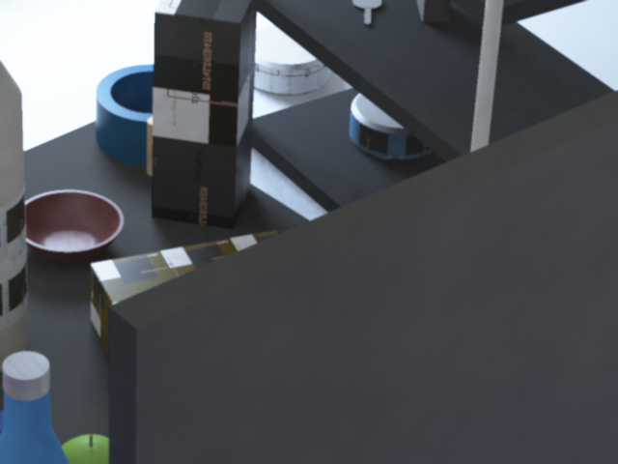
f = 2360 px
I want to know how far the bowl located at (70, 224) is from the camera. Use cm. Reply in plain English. Measured from the camera, the bowl located at (70, 224) is 205.3 centimeters away.
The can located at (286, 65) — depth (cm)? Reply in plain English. The range from the camera to the can located at (286, 65) is 224.2 centimeters.
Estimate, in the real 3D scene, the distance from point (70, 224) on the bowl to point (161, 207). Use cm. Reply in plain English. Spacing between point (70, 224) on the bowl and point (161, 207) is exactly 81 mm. The segment joining point (70, 224) on the bowl and point (161, 207) has a length of 8.1 centimeters.
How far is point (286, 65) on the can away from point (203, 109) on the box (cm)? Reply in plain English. The straight-line distance between point (286, 65) on the can and point (203, 109) on the box is 25.3 centimeters.
